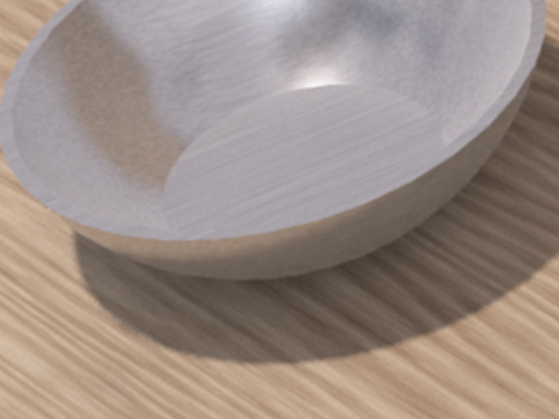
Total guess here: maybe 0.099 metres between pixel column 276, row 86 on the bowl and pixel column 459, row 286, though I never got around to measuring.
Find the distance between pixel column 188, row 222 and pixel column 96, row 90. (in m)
0.039 metres
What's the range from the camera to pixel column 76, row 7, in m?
0.72 metres
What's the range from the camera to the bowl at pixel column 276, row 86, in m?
0.729 metres
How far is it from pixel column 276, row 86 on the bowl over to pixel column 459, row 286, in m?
0.082 metres
